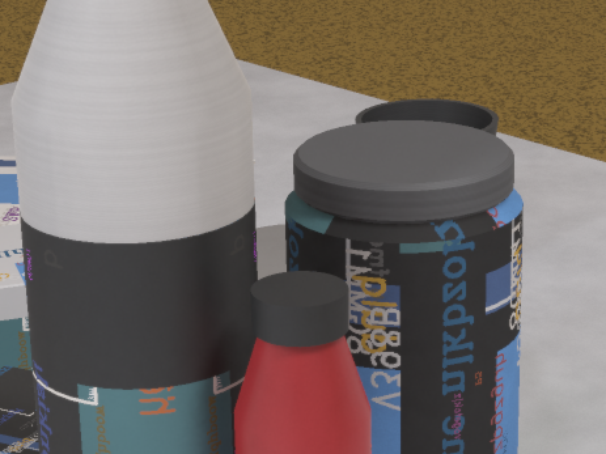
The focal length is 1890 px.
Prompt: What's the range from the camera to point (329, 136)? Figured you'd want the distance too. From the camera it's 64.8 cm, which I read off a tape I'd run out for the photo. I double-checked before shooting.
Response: 64.8 cm

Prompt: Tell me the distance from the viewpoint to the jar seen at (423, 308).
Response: 60.8 cm

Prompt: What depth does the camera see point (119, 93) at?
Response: 51.6 cm

